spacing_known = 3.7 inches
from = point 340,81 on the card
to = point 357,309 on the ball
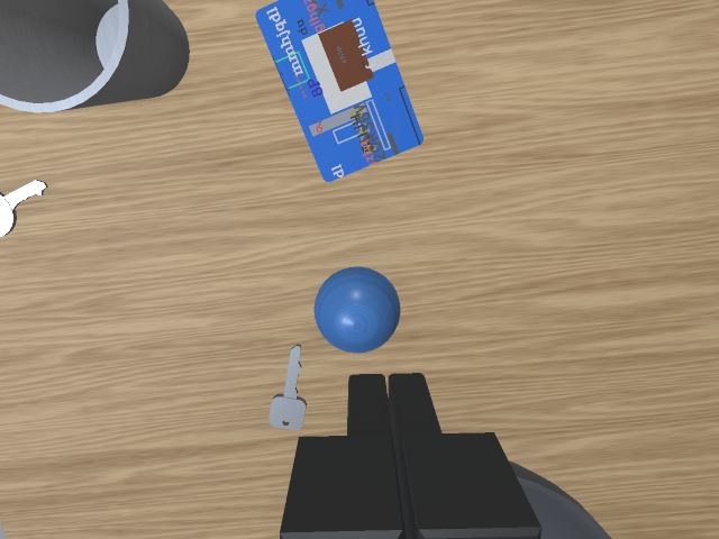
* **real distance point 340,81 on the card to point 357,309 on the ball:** 3.7 inches
